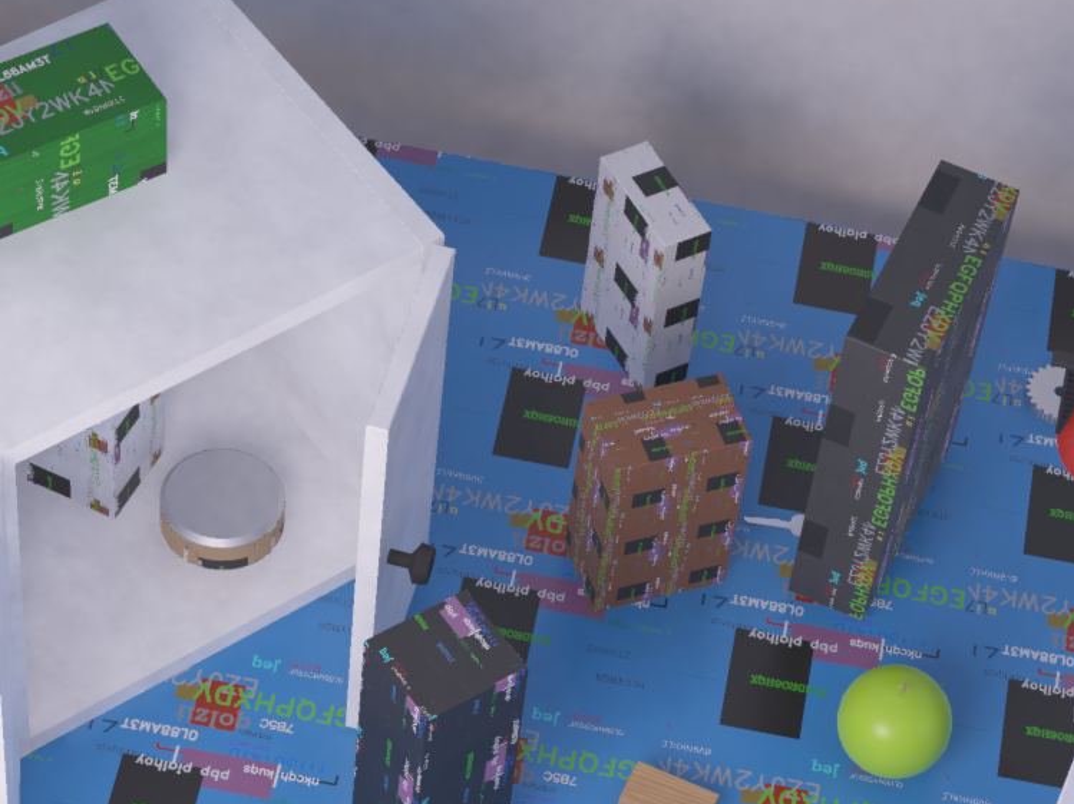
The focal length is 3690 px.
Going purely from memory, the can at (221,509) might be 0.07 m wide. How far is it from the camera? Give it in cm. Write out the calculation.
Real size ~ 8.4 cm
Edges: (159, 509), (284, 509)
Size in the image = 284 - 159 = 125 px
Depth = focal length * real size / size in the image = 3690 * 8.4 / 125 = 248.0 cm
